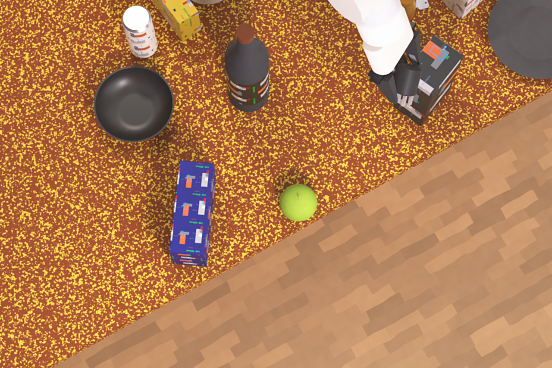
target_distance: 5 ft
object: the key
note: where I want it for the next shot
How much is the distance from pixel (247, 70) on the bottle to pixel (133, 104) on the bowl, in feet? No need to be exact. ~1 ft
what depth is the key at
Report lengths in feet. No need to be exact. 8 ft or so.
